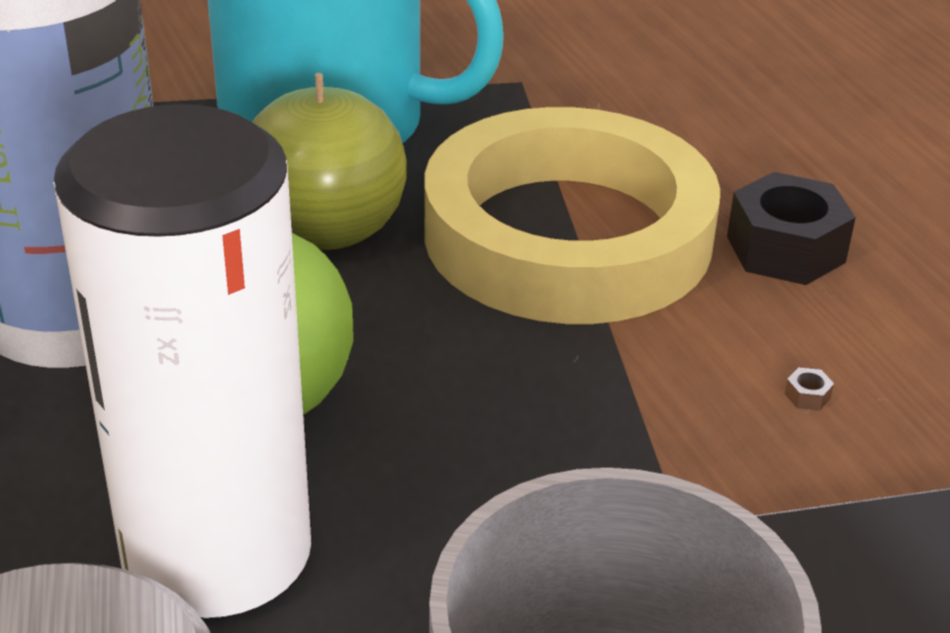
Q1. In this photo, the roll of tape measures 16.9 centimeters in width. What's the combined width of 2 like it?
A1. 33.8 centimeters.

